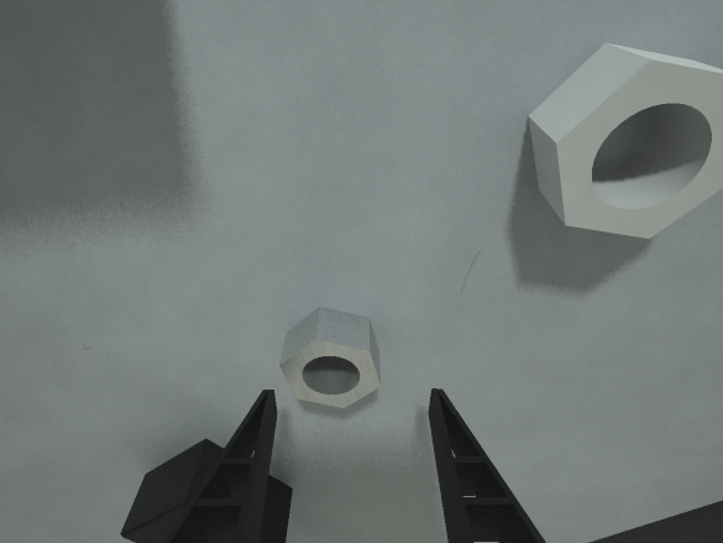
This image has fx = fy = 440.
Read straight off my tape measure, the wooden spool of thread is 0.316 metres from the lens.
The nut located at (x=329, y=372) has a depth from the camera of 0.135 metres.
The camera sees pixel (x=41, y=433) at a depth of 0.165 metres.
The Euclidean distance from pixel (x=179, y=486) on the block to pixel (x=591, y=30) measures 0.177 metres.
